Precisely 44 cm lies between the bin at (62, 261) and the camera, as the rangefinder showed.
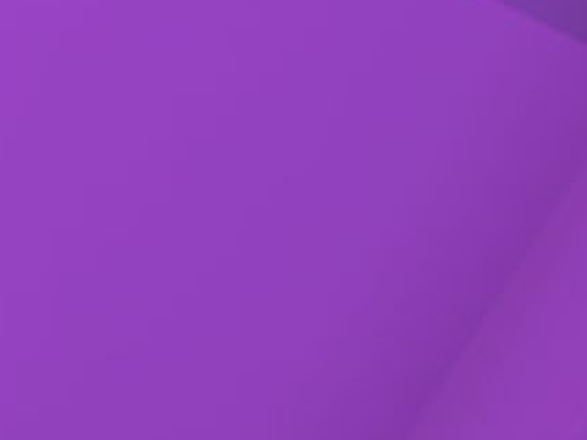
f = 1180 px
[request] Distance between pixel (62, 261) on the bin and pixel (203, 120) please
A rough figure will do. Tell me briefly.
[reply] Straight line: 7 cm.
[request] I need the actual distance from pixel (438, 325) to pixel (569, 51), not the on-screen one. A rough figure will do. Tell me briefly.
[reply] Straight line: 11 cm.
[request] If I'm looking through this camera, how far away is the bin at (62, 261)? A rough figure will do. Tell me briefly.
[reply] 44 cm from the camera.
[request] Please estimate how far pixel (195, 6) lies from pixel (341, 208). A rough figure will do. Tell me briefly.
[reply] 9 cm
